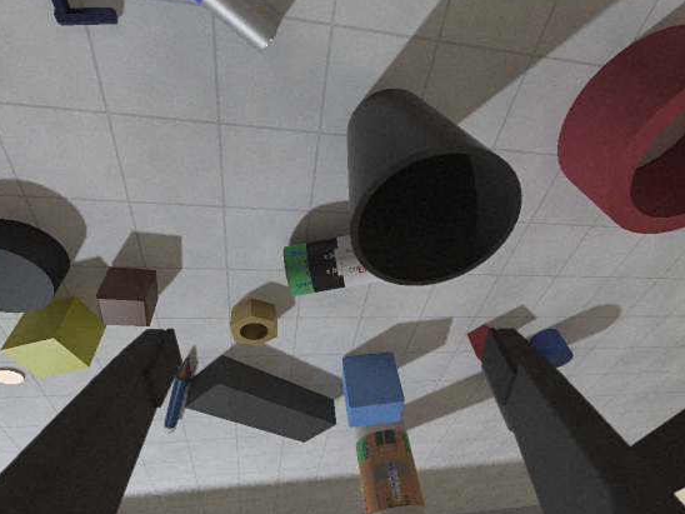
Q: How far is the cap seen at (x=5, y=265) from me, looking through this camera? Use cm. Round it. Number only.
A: 21
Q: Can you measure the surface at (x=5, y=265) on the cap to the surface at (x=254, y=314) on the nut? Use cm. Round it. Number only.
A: 14
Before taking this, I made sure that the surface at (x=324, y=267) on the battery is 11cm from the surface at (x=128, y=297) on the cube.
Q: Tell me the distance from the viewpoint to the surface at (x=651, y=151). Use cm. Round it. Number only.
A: 22
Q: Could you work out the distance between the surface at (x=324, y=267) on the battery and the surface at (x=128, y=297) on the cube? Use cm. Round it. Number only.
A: 11
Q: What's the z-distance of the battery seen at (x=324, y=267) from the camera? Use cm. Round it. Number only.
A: 21
